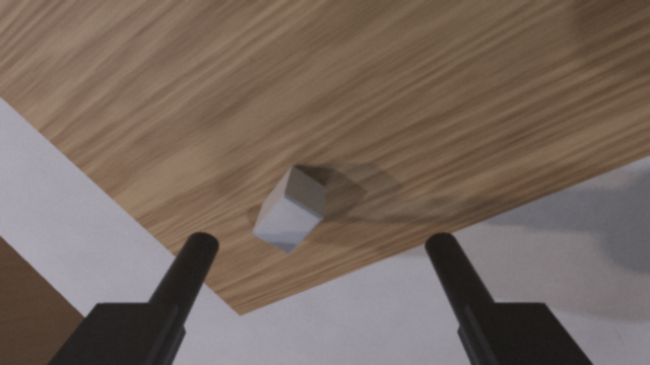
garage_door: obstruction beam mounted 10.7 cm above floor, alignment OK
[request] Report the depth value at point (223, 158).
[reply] 12.4 cm
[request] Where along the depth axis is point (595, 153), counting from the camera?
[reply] 11.8 cm
